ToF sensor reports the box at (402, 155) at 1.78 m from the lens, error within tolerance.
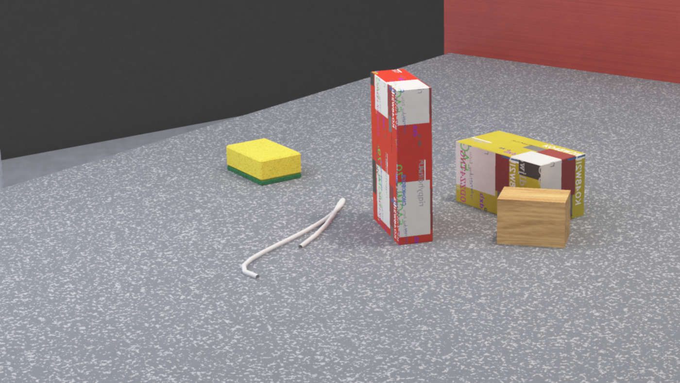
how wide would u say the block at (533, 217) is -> approximately 0.09 m
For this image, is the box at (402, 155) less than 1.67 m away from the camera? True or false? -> false
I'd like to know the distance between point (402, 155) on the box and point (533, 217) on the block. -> approximately 0.18 m
